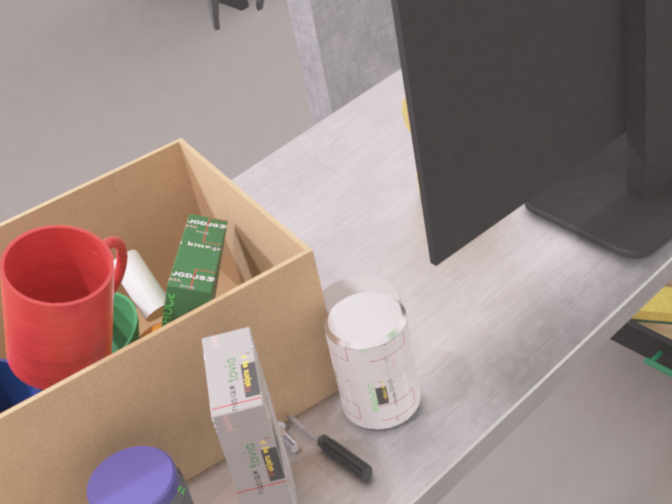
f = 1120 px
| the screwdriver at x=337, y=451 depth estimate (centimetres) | 100.3 |
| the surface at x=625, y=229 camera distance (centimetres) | 118 |
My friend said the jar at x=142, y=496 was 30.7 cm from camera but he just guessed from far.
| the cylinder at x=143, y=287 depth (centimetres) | 108.7 |
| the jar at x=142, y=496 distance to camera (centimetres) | 87.4 |
